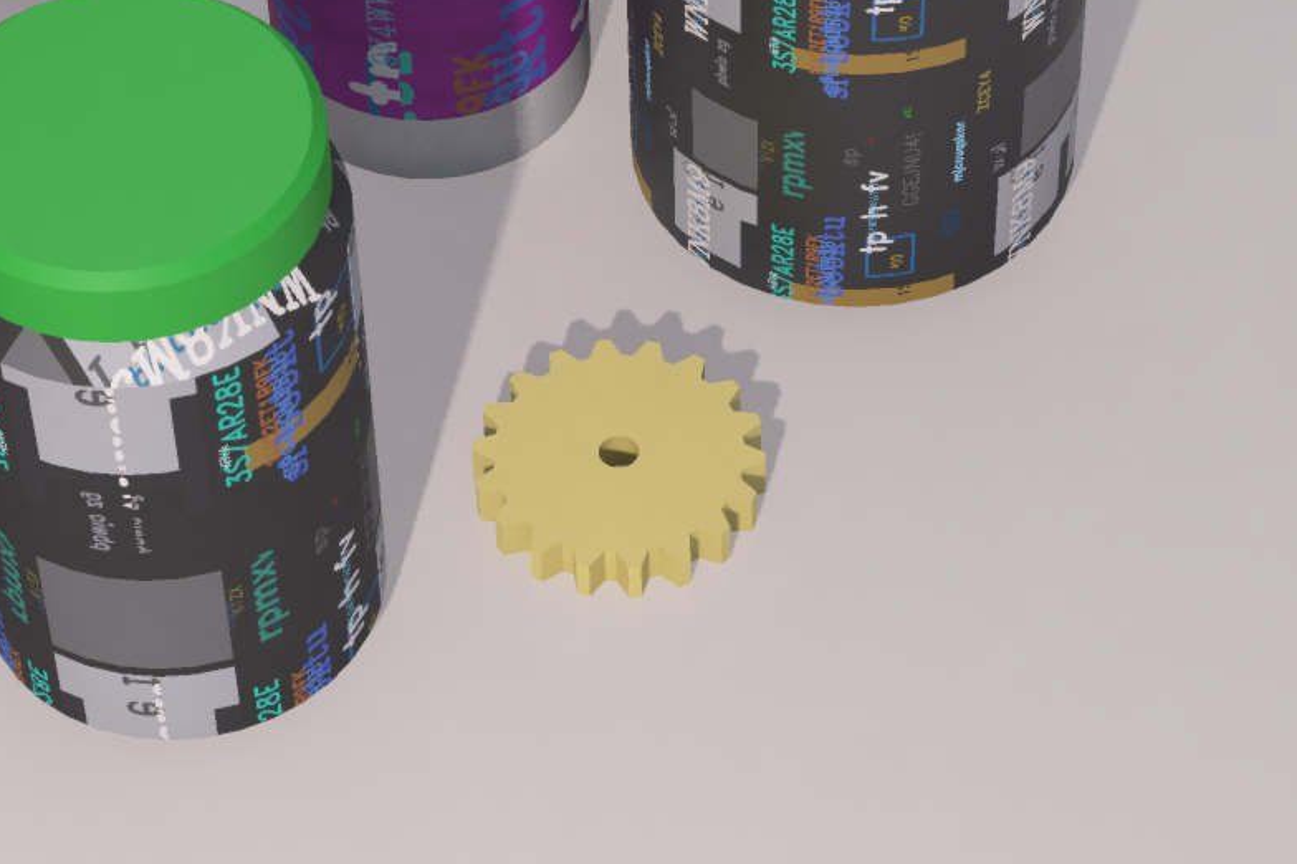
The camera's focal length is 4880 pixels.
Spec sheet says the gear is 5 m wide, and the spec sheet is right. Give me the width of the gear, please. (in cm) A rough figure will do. That 5 m doesn't fit this picture. I'd estimate 5 cm.
